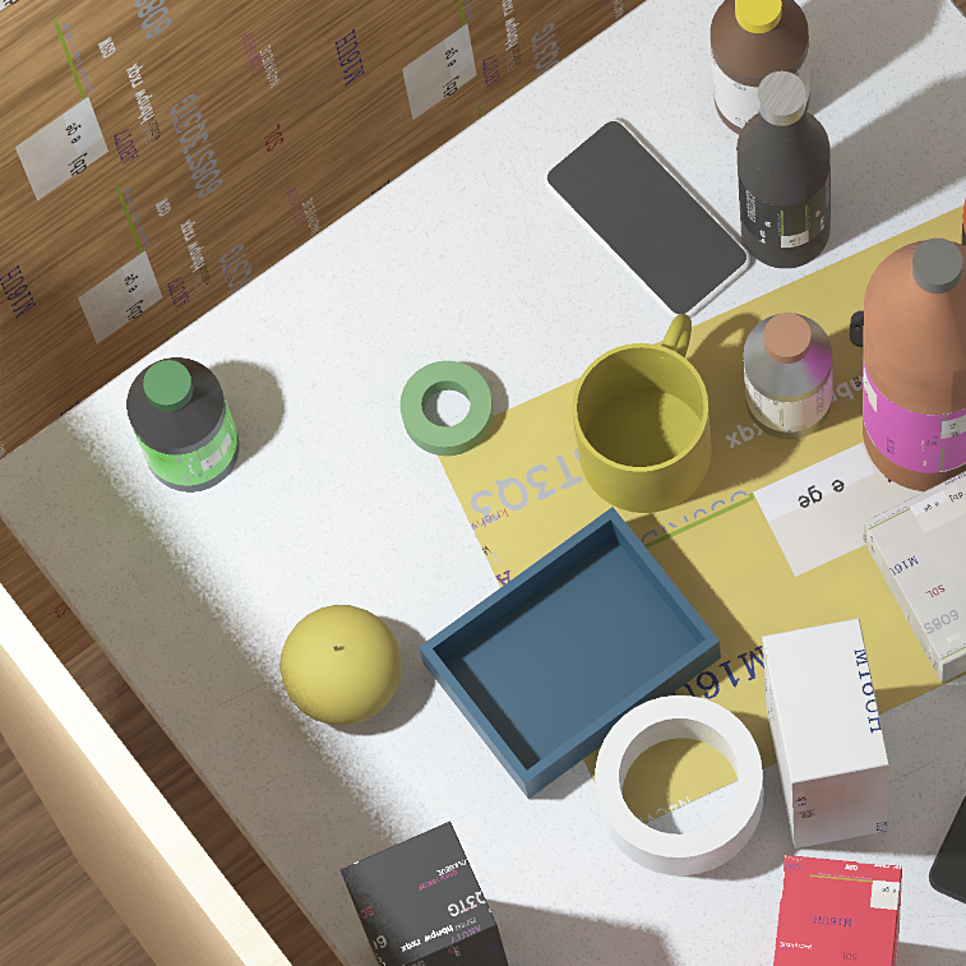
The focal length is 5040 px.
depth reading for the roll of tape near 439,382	3.3 m
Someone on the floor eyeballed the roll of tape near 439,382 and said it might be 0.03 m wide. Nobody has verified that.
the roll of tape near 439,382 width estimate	0.06 m
